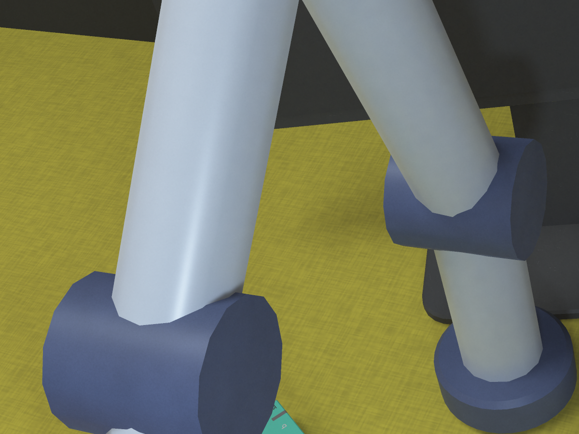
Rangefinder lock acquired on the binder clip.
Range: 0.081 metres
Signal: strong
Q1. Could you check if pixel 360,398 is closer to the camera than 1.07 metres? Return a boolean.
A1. True

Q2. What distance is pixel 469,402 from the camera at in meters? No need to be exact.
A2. 0.85 metres

